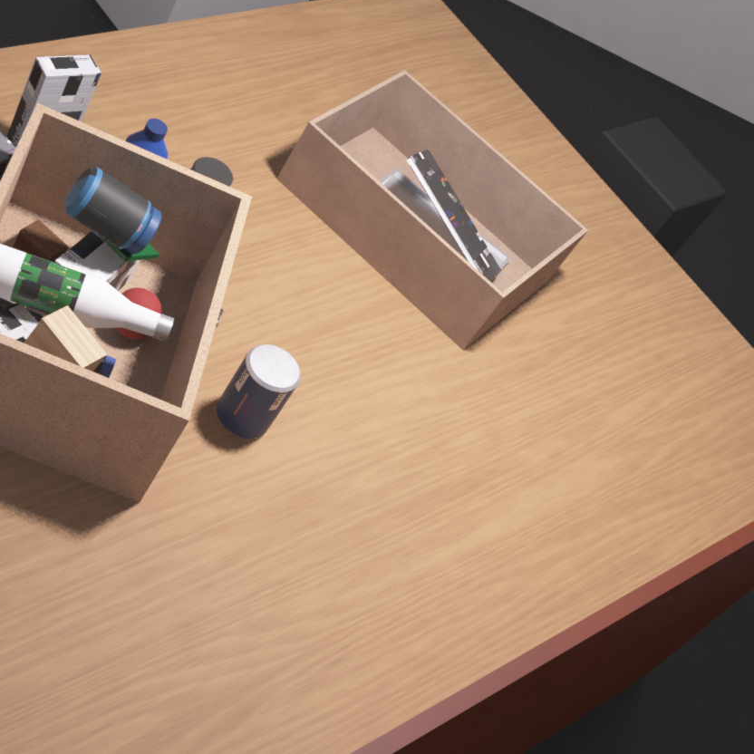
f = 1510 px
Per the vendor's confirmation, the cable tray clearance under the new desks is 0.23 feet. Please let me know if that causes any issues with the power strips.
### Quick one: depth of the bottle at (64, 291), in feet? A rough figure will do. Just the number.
6

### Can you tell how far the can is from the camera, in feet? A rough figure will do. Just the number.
6

